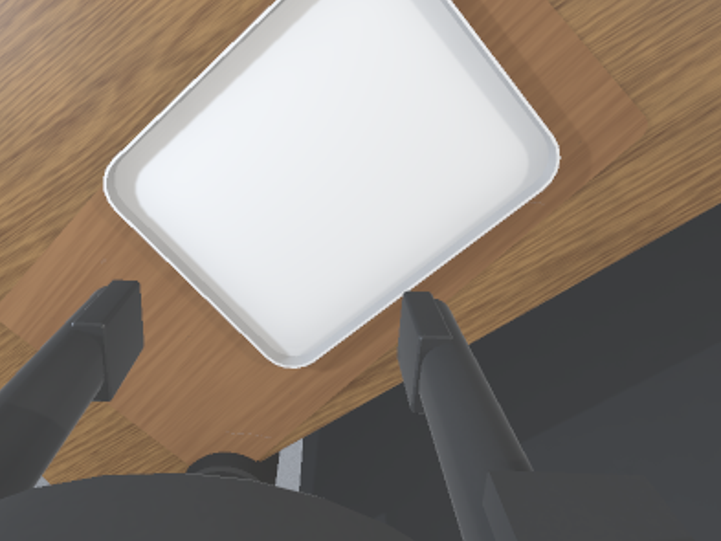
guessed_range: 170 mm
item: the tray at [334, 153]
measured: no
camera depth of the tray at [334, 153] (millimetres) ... 372
